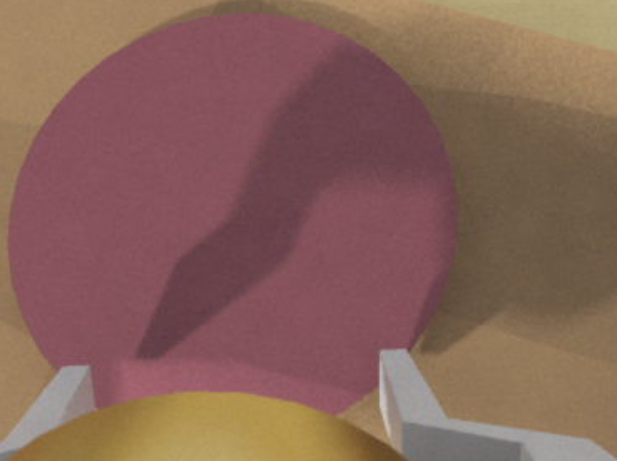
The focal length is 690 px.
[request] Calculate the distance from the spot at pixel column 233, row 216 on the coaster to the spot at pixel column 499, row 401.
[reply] approx. 67 mm
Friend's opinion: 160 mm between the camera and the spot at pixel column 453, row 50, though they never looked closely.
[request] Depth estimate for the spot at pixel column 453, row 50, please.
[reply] approx. 163 mm
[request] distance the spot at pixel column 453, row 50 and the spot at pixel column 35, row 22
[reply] approx. 106 mm
